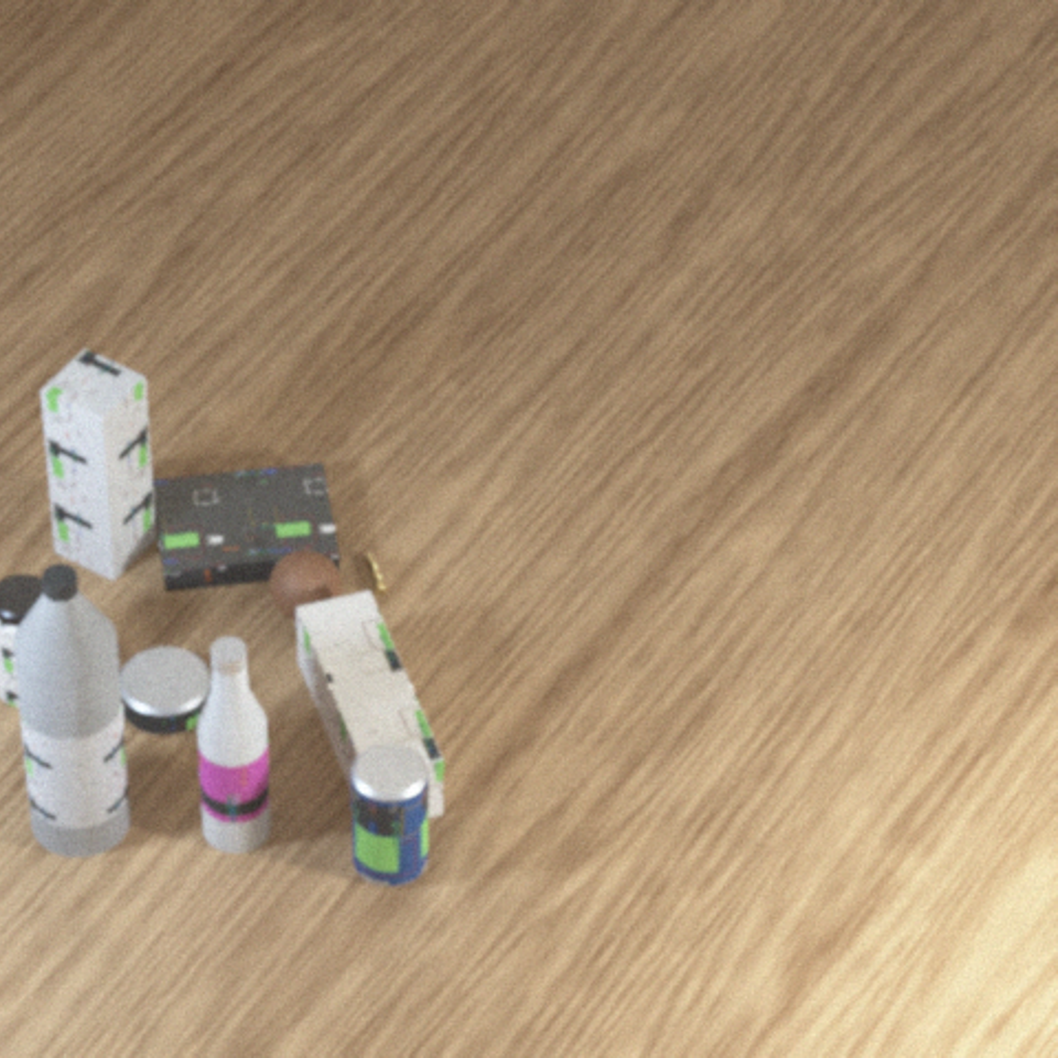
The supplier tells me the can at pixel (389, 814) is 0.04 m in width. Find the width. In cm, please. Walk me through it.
Physical size = 4.0 cm (your figure)
No estimate is needed, so the answer is 4.0 cm.
